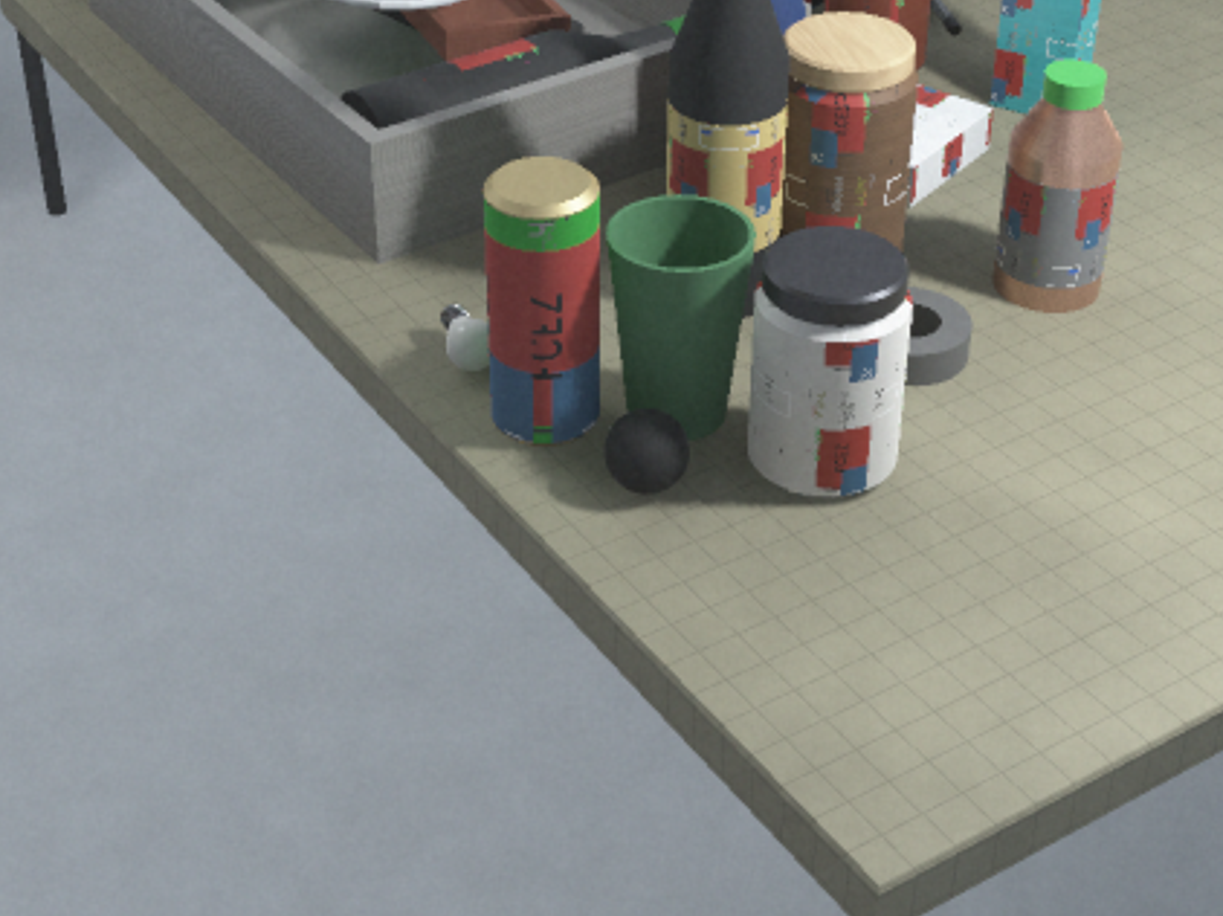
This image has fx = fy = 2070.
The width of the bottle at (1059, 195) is 53 millimetres.
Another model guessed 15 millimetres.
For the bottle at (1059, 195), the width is 53 millimetres.
